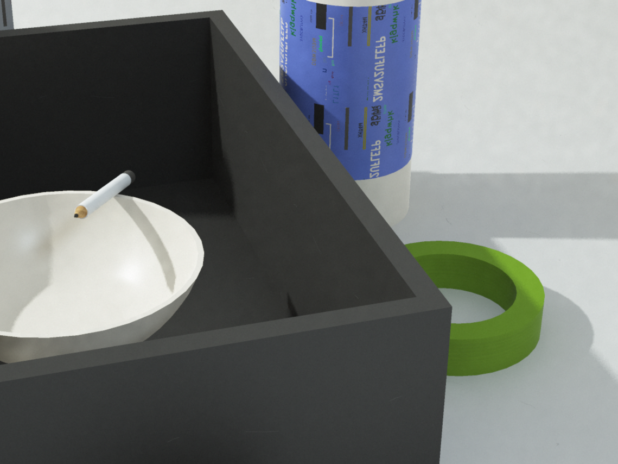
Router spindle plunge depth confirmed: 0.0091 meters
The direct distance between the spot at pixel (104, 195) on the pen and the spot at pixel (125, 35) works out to 0.194 meters.
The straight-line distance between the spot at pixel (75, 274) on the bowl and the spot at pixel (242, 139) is 0.162 meters.
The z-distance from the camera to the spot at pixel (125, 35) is 0.862 meters.
